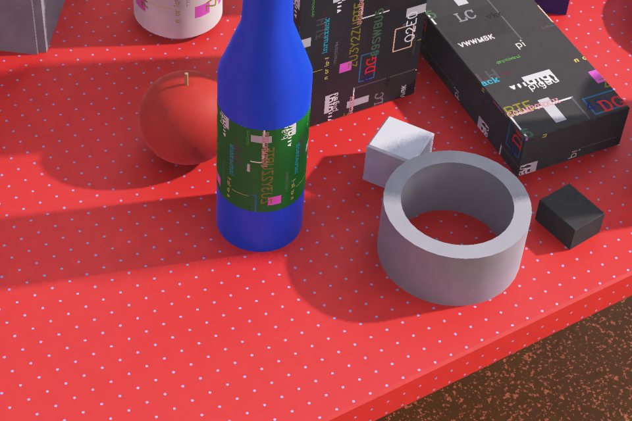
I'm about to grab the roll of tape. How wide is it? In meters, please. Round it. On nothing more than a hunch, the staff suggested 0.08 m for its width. Around 0.1 m across.
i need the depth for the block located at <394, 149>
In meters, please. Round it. I'd estimate 1 m.
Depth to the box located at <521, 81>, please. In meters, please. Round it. Looks like 1.06 m.
